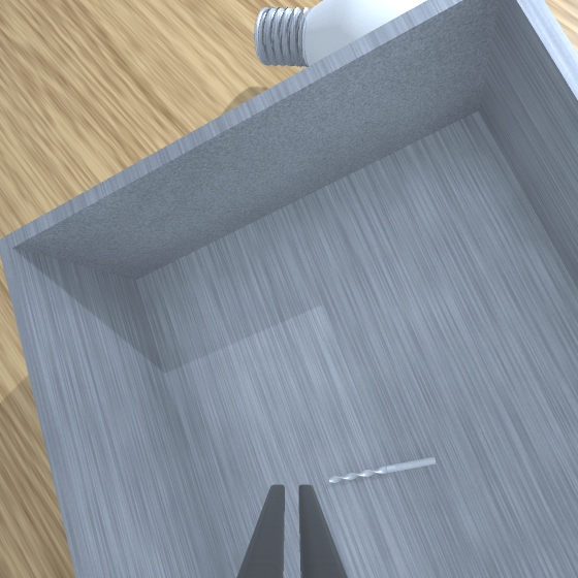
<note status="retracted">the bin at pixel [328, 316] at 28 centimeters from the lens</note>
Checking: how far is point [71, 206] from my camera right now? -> 18.2 centimeters.
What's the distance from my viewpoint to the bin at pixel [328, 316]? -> 23.1 centimeters.
